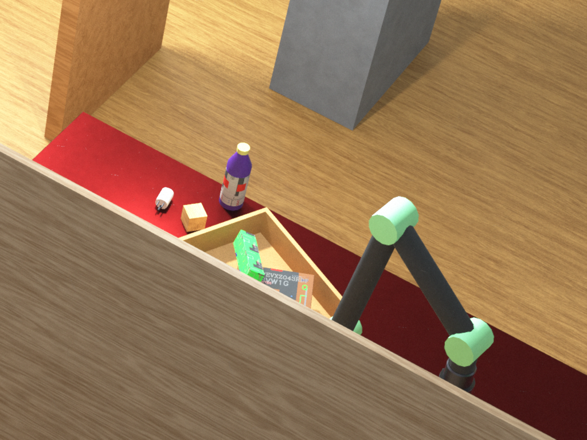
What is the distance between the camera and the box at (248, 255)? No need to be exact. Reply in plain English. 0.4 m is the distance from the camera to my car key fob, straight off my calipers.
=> The box at (248, 255) has a depth from the camera of 4.5 m.
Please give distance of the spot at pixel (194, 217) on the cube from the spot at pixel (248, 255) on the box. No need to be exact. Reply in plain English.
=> The distance from the spot at pixel (194, 217) on the cube to the spot at pixel (248, 255) on the box is 0.2 m.
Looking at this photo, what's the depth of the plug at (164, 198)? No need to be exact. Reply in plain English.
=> Along the camera's viewing axis, the plug at (164, 198) is 4.8 m out.
